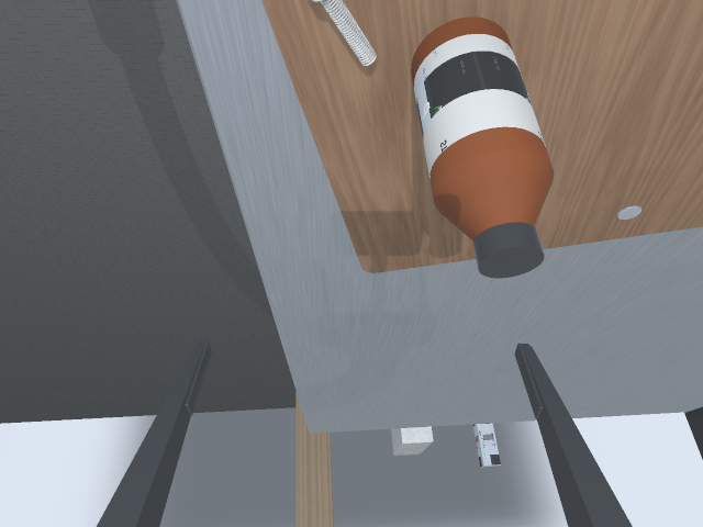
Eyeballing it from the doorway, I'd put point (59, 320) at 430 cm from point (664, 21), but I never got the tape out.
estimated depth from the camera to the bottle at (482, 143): 22.2 cm
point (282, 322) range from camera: 63.2 cm
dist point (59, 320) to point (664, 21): 286.7 cm
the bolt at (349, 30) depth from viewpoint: 25.5 cm
